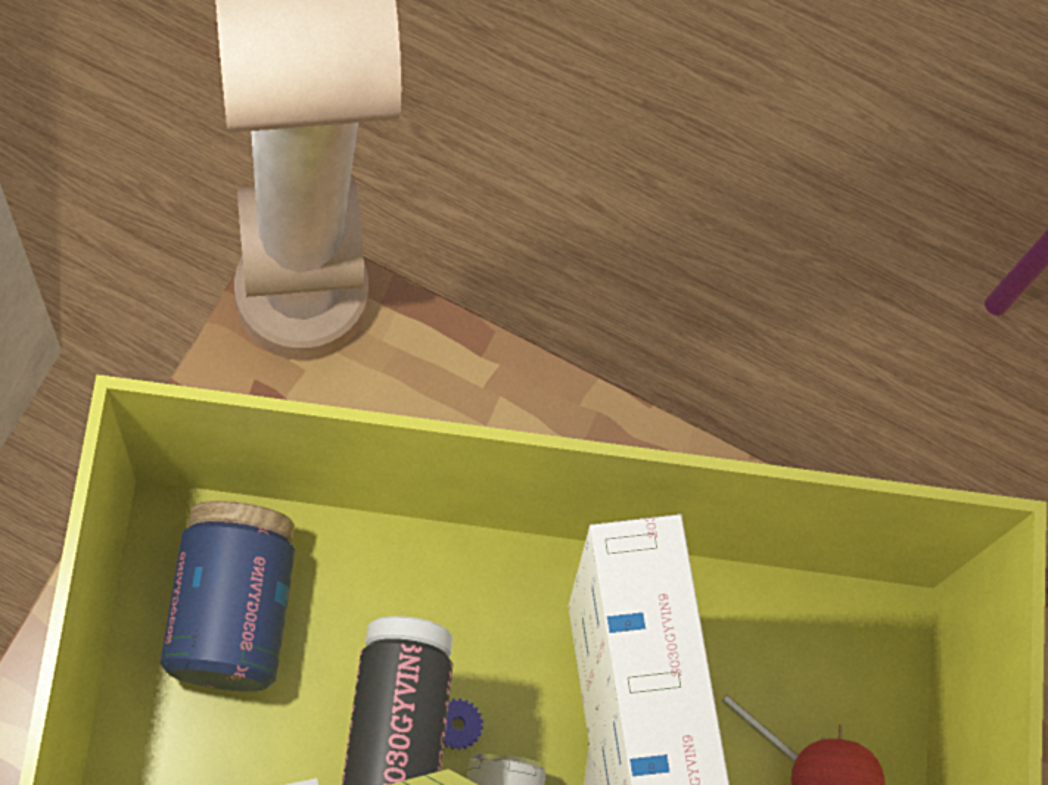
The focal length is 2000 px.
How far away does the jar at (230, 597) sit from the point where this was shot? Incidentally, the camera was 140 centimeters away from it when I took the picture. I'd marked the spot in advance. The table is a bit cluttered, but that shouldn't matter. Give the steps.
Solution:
Distance ≈ 140.0 cm (from the question)
There's nothing to calculate: the depth is 140.0 cm.
